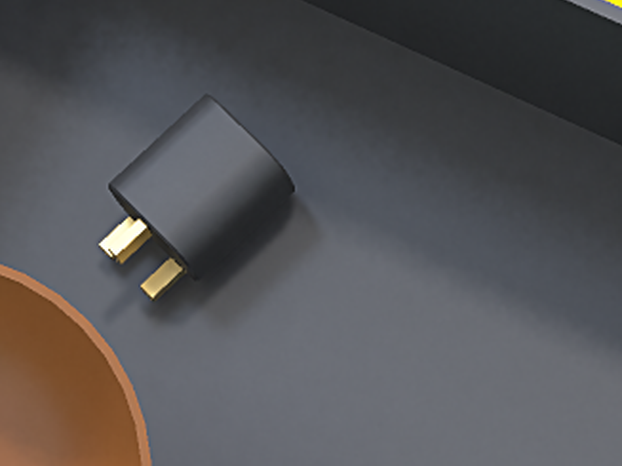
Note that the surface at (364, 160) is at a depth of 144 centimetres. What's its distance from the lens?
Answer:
144 centimetres
